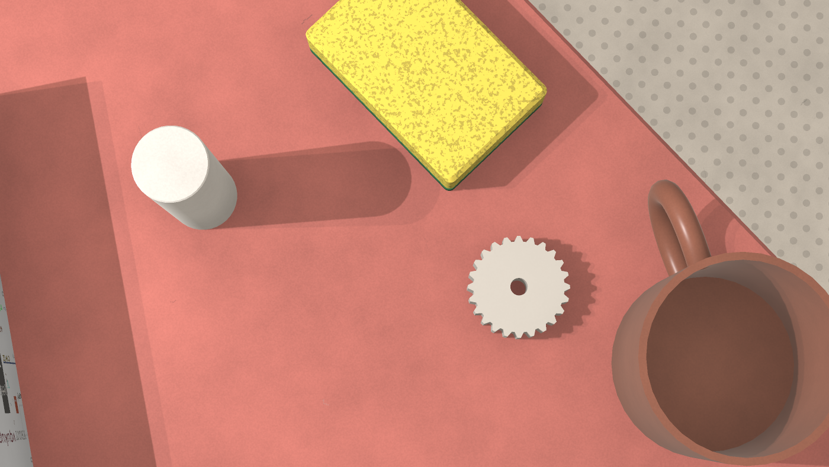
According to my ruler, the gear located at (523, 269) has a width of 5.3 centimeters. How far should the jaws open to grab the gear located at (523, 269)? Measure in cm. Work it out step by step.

Physical size = 5.3 cm (from the question)
There's nothing to calculate: the width is 5.3 cm.
